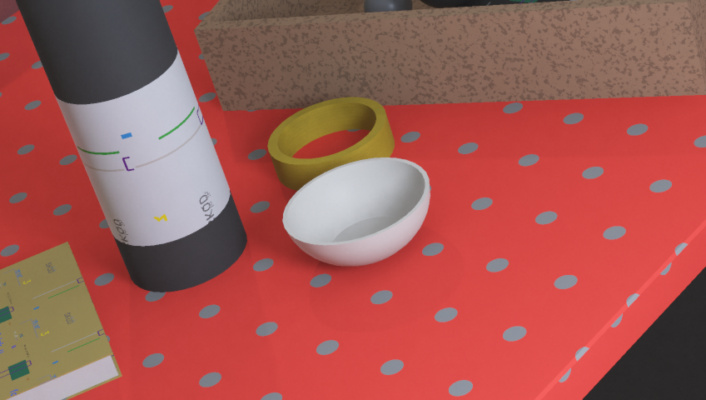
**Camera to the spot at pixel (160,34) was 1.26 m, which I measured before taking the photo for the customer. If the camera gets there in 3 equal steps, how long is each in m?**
0.42

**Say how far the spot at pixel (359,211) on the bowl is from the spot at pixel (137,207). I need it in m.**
0.16

